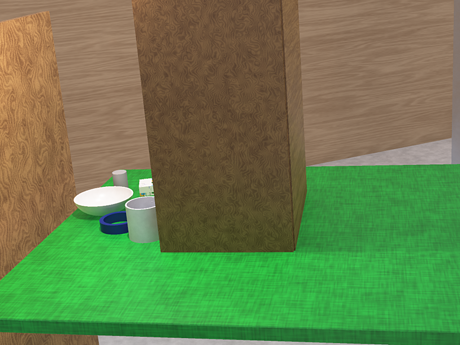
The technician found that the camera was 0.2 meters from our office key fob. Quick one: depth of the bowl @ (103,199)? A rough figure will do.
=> around 1.9 meters
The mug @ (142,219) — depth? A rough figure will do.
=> around 1.7 meters
